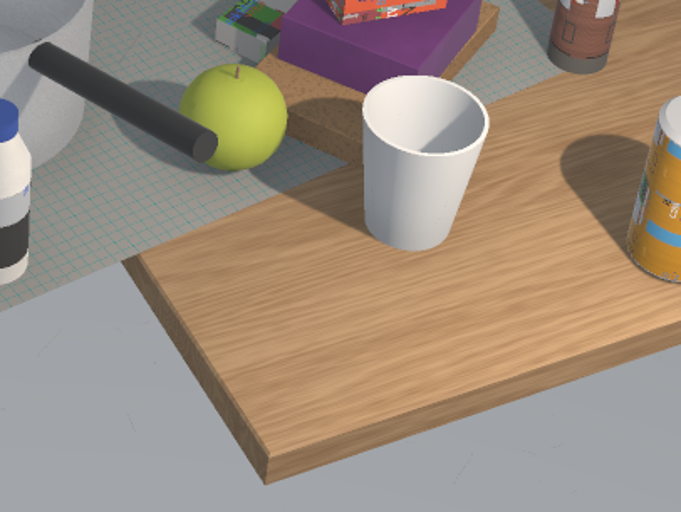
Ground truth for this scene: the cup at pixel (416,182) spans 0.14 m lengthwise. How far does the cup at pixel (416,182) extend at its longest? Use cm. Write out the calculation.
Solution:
Real size = 14.0 cm (as stated)
So the length is 14.0 cm.
